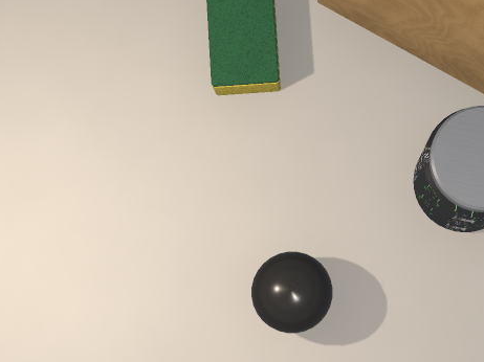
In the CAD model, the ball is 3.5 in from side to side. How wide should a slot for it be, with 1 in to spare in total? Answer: 4.5 in
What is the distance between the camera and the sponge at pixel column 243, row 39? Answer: 48.6 in
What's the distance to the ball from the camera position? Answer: 45.1 in
